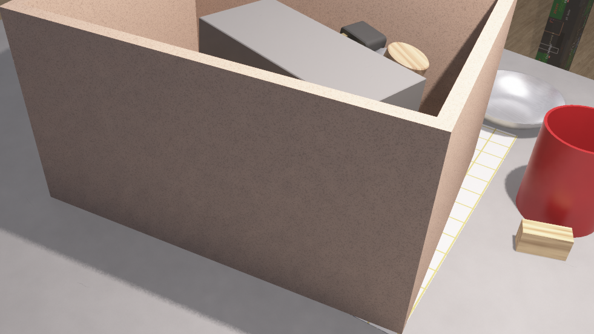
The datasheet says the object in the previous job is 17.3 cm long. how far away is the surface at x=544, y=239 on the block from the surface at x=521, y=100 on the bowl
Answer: 30 cm
